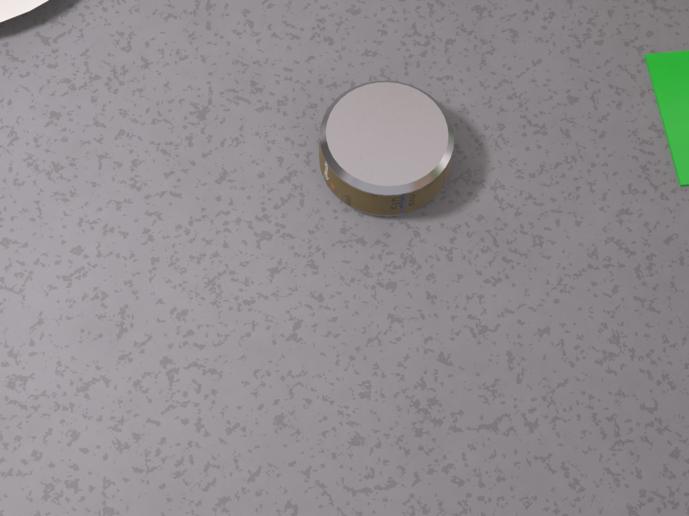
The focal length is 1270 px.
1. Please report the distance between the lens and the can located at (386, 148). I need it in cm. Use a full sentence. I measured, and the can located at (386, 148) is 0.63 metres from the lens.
The distance from the camera to the can located at (386, 148) is 63 centimetres.
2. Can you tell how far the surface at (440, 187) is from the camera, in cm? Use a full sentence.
Seen from the camera, the surface at (440, 187) lies at a depth of 64.4 centimetres.
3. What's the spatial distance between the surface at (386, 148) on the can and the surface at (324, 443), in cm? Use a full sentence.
A straight line from the surface at (386, 148) on the can to the surface at (324, 443) would be 14.9 centimetres long.
